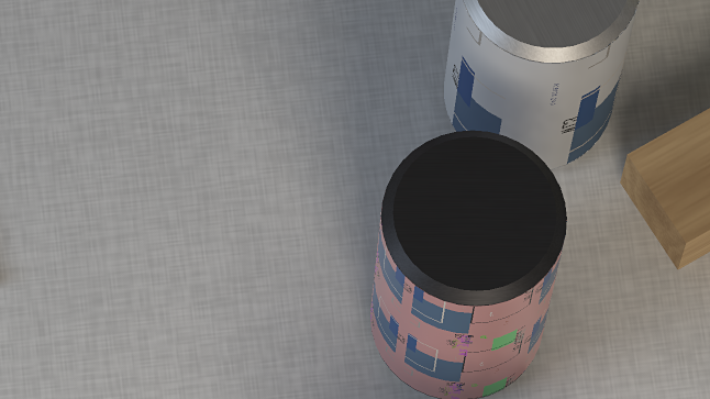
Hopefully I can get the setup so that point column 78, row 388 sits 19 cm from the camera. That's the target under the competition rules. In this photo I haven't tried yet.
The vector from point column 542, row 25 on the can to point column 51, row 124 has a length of 22 cm.
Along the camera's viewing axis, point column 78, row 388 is 161 cm out.
